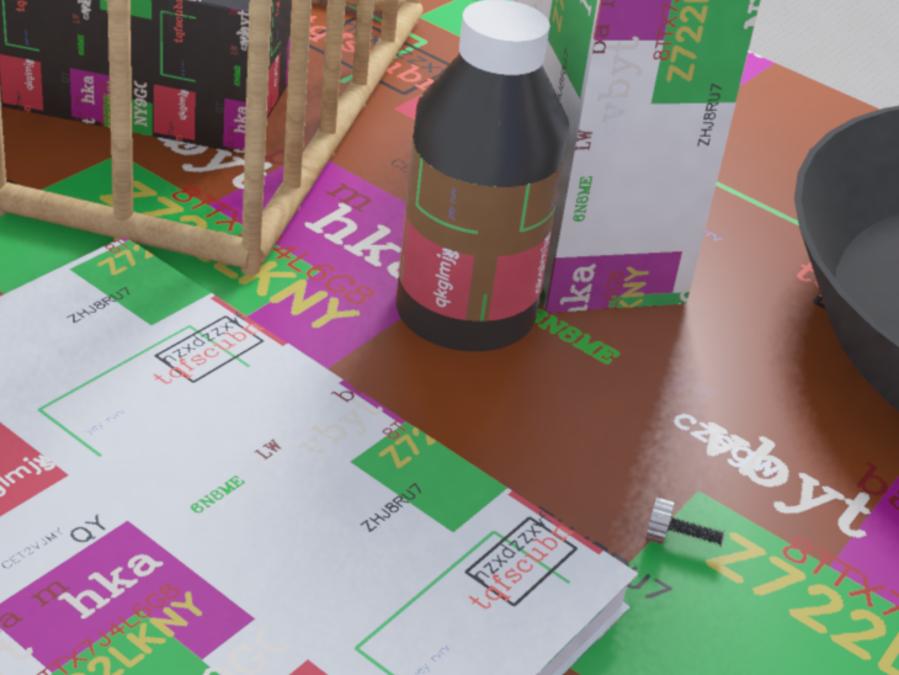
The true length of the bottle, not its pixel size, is 13.3cm.
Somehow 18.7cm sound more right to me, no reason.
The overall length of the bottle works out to 13.3cm.
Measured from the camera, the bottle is 52cm away.
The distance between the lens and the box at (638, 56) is 53cm.
